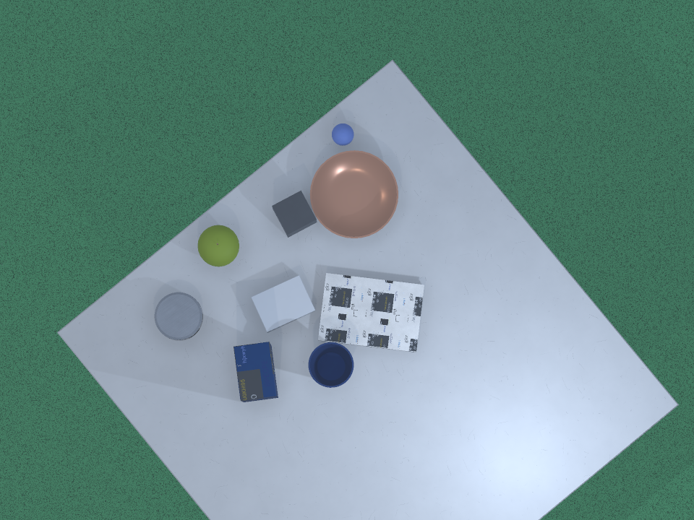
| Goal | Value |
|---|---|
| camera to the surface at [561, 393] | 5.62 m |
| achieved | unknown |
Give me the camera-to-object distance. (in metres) 4.69 m.
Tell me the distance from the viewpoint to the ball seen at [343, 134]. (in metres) 4.68 m.
